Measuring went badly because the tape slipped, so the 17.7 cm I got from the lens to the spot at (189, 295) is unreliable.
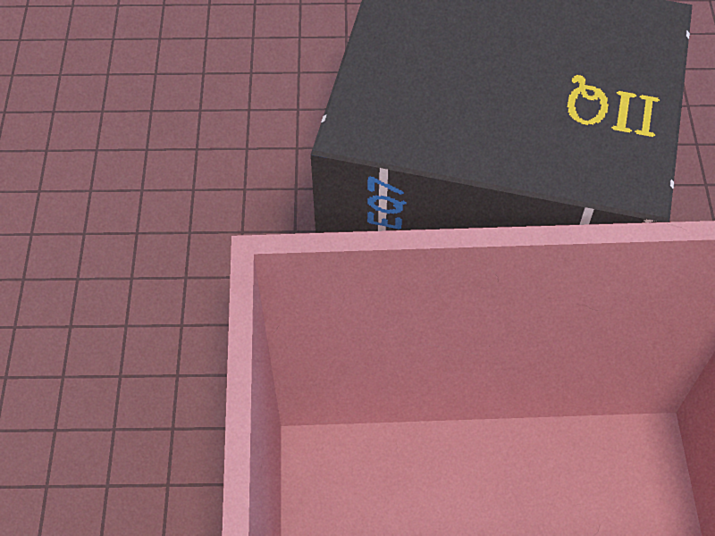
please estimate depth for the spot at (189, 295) roughly 30.9 cm
